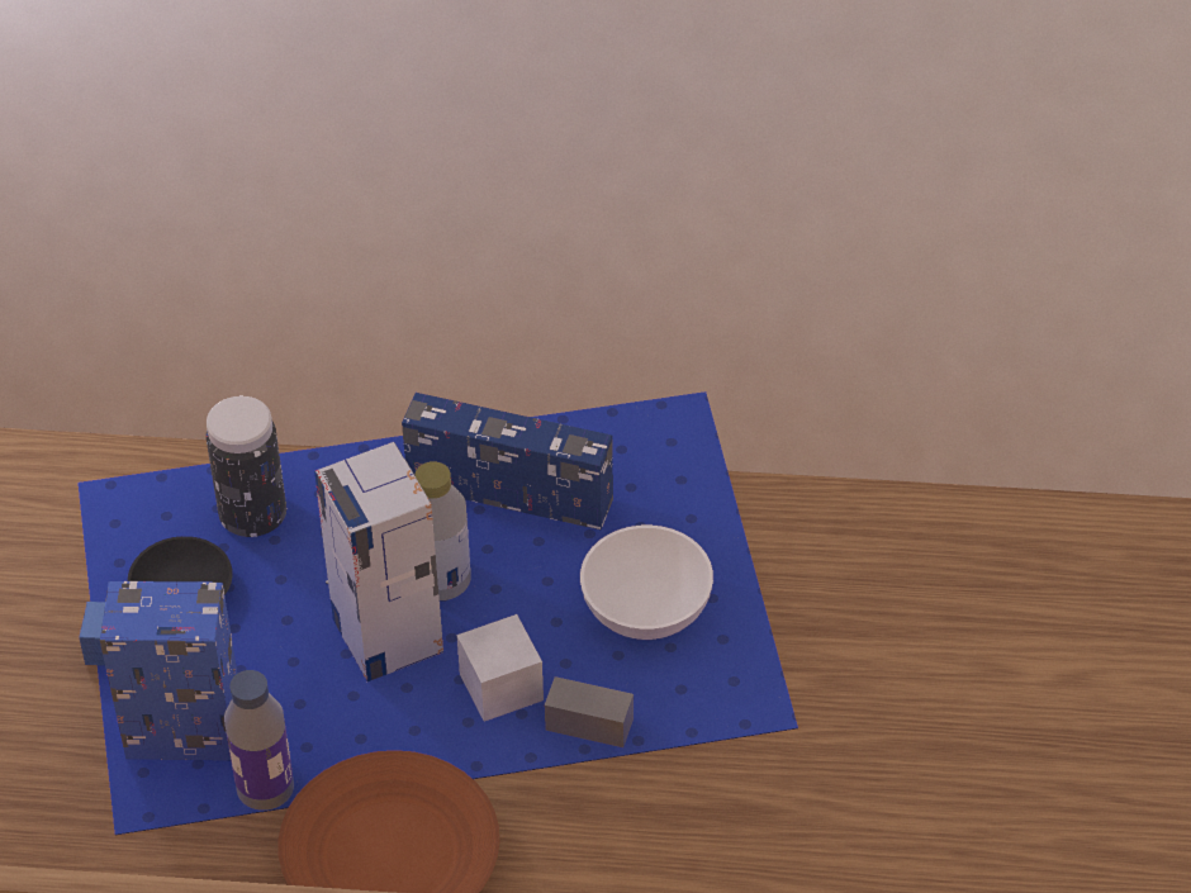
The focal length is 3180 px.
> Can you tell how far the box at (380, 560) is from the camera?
2.61m.
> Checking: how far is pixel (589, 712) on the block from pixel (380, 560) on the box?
0.22m.
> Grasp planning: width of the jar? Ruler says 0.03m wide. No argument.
0.03m.
